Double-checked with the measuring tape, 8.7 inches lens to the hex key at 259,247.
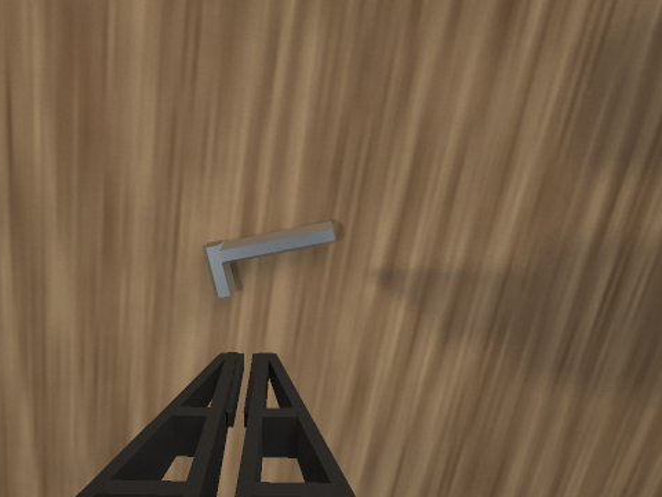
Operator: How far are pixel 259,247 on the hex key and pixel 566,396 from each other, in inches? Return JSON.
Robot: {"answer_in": 7.6}
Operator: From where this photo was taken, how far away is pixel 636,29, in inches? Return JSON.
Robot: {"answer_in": 8.7}
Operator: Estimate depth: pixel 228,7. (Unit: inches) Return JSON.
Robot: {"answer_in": 7.8}
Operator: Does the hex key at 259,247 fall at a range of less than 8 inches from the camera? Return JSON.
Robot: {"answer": false}
